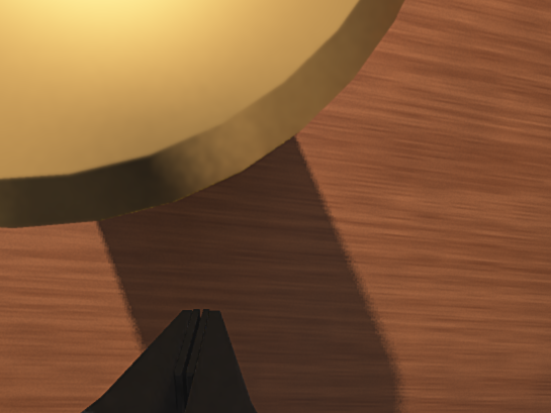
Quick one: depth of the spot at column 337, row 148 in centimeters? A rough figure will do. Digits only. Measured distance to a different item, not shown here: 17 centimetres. 14
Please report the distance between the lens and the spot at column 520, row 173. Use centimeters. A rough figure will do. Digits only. 16
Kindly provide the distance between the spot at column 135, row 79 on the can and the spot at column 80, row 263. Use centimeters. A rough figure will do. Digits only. 12
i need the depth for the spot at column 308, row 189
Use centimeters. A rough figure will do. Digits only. 14
